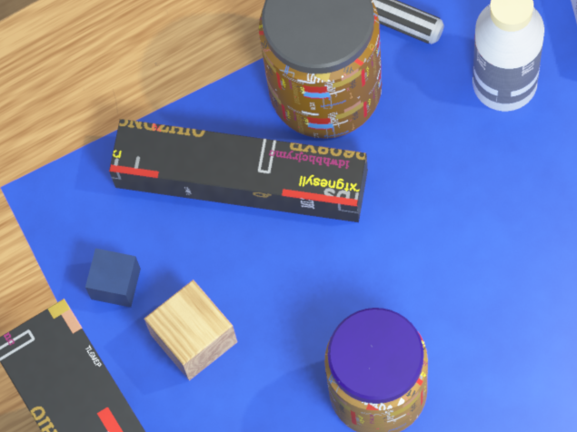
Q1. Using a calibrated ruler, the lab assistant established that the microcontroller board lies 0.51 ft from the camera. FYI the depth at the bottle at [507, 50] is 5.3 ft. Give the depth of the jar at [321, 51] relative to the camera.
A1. The depth is 5.2 ft.

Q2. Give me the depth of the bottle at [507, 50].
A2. The camera is 5.3 ft from the bottle at [507, 50].

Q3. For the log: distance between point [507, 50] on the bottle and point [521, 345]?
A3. It comes to 0.7 ft.

